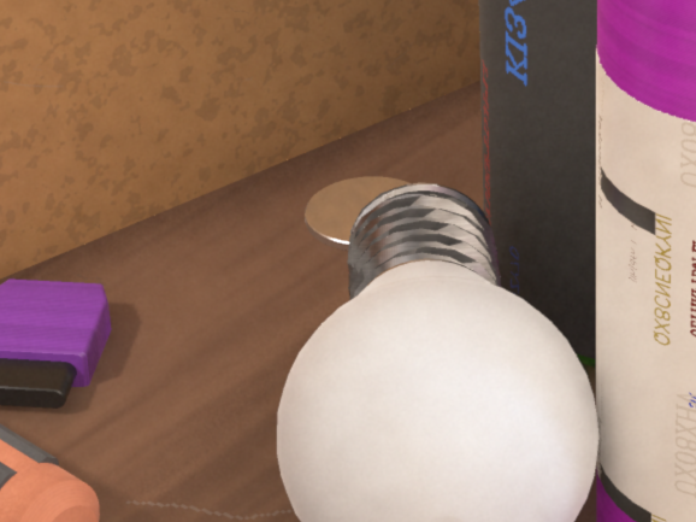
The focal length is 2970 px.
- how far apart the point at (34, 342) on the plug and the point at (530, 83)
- 100 millimetres
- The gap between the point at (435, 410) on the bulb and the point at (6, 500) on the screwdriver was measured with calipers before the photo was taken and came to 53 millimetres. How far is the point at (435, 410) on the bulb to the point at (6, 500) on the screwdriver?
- 53 millimetres
